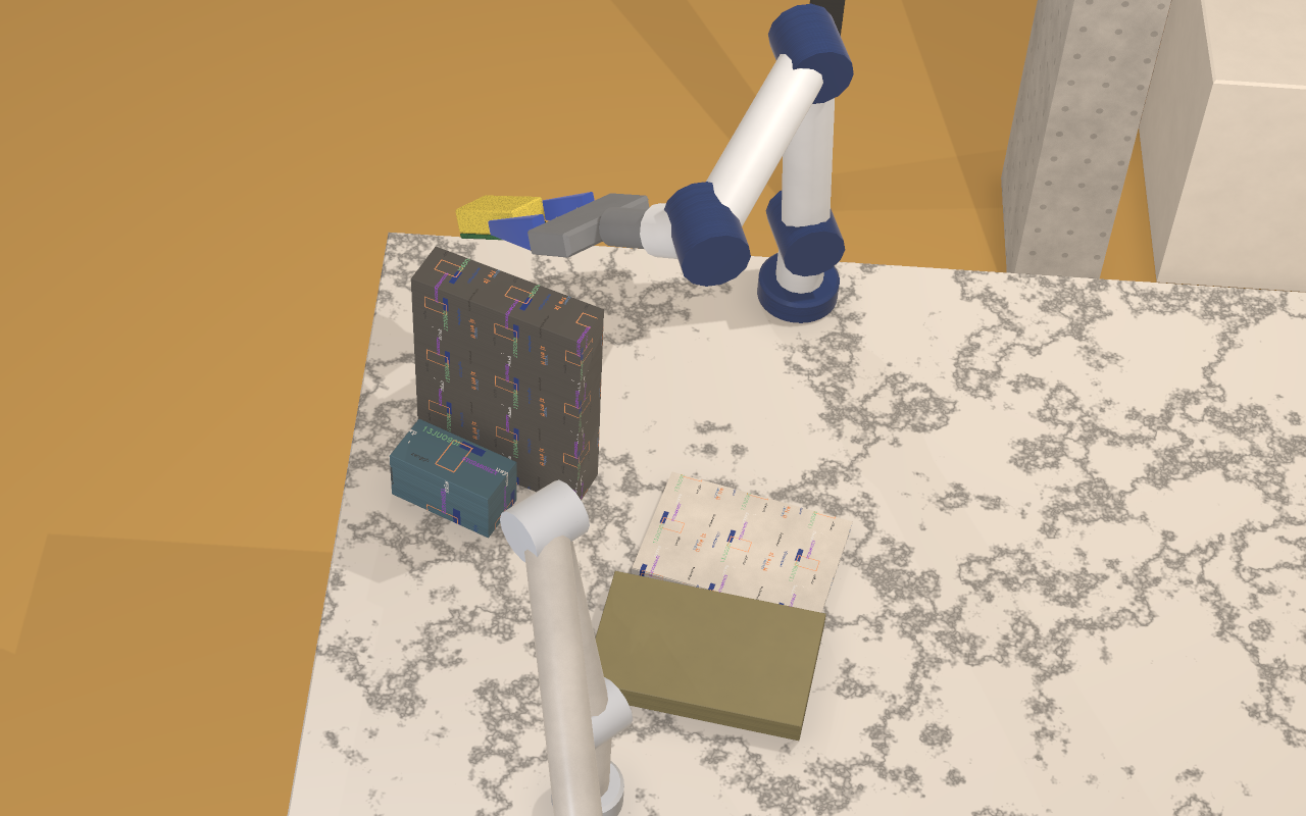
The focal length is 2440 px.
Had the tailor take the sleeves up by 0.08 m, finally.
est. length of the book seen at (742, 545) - 0.21 m
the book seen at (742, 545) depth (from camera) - 2.75 m
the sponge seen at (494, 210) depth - 2.78 m
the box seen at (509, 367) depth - 2.66 m
